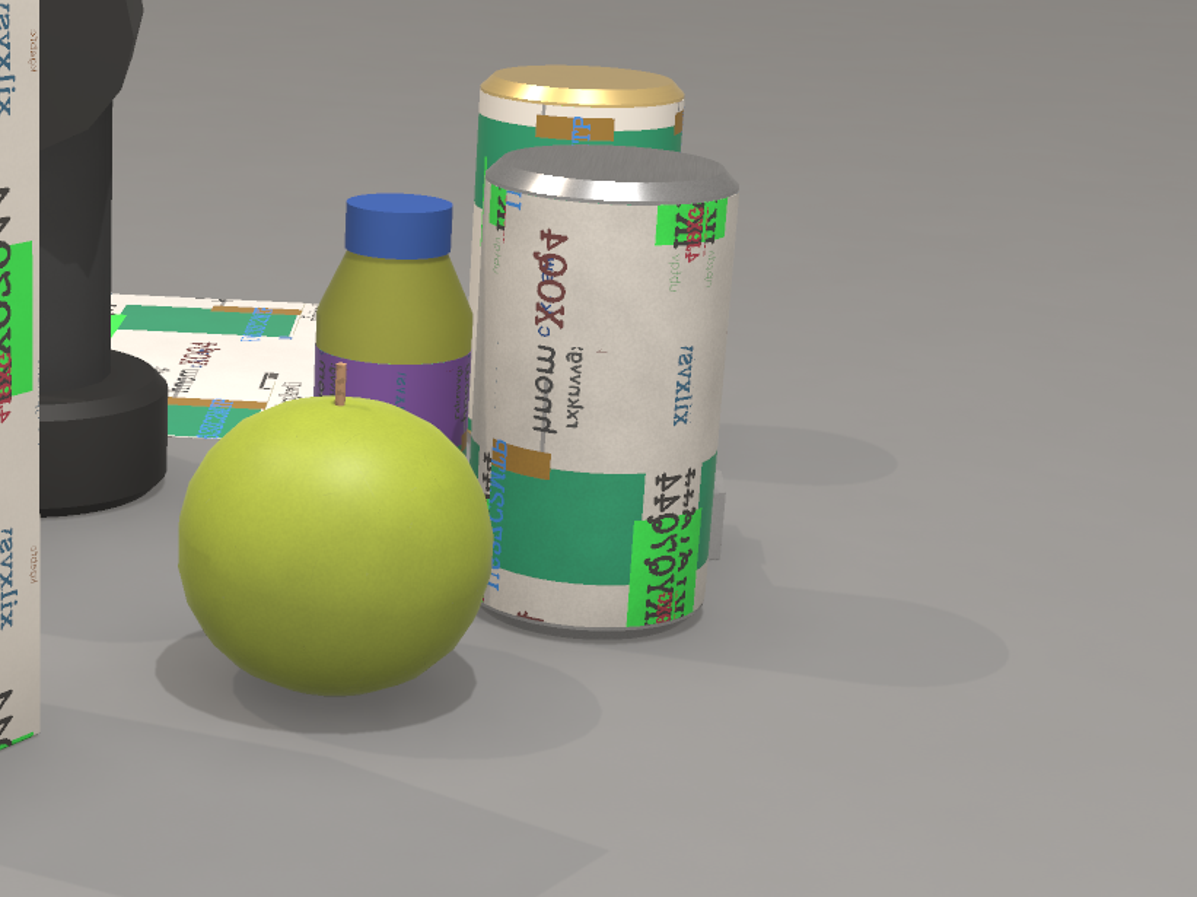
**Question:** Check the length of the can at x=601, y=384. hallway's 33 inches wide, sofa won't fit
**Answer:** 5.1 inches

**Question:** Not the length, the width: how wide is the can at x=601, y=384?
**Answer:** 2.5 inches

